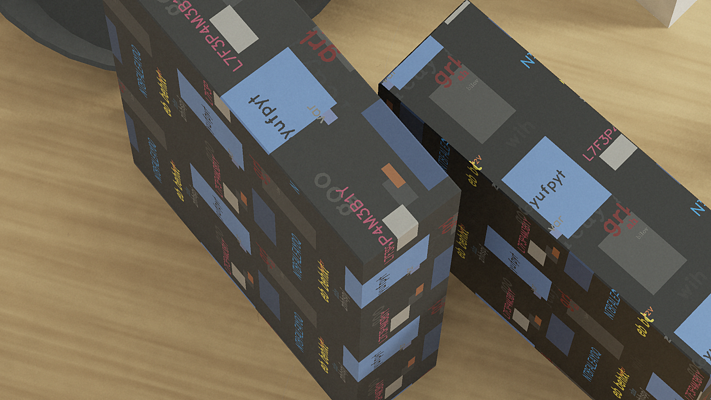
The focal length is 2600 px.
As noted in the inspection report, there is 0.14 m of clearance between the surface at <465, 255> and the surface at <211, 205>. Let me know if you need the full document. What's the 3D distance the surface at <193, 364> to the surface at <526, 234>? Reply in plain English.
I get 0.22 m.
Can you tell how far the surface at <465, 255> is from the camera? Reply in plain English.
Depth: 1.36 m.
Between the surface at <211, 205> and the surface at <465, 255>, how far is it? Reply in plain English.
I get 0.14 m.
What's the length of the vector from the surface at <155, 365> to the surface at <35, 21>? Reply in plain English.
0.2 m
